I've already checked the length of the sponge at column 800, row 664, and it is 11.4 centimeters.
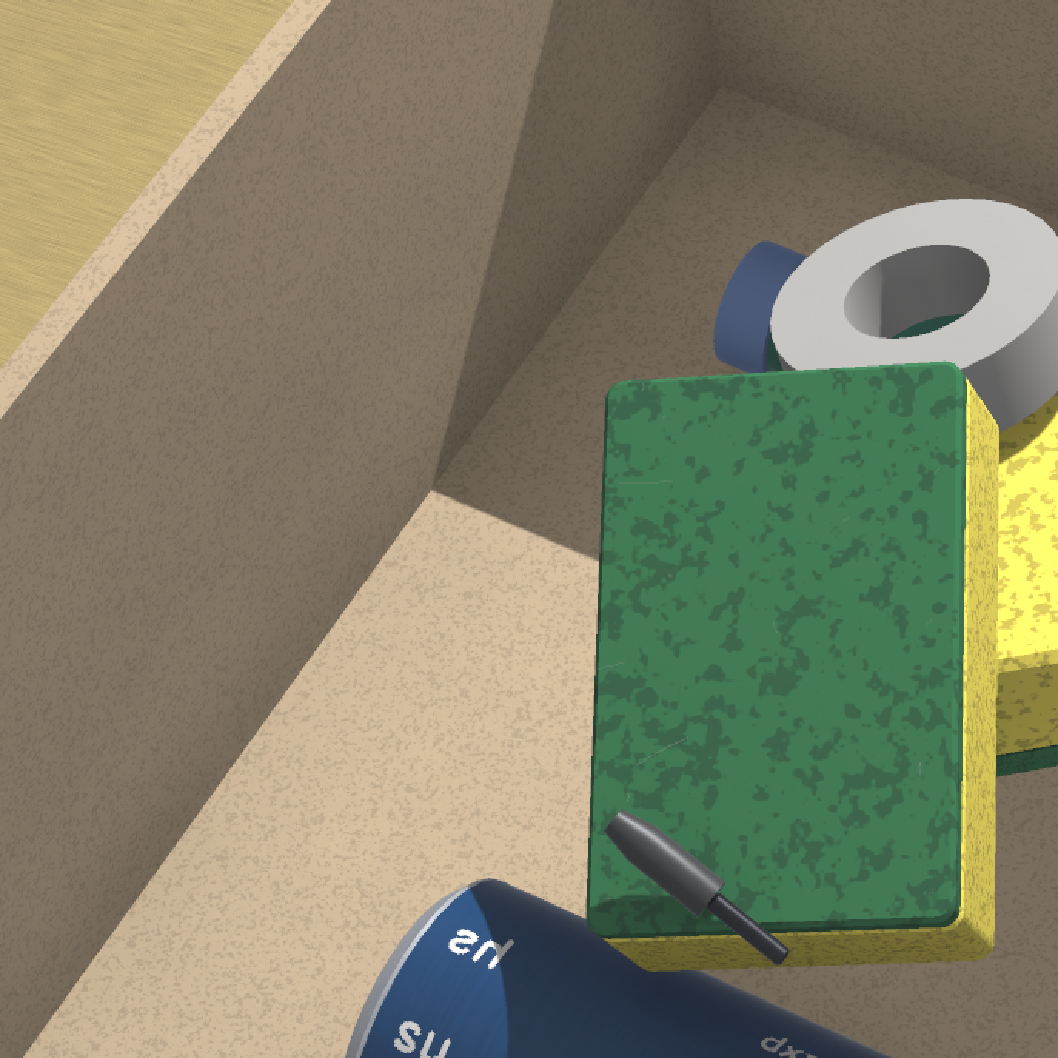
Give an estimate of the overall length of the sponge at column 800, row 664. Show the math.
True size ≈ 11.4 cm (as stated)
No estimate is needed, so the answer is 11.4 cm.
